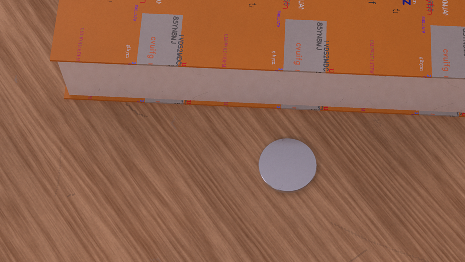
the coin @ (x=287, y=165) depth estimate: 38cm
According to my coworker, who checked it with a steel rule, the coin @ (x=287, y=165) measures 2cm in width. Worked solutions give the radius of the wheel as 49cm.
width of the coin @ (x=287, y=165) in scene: 2cm
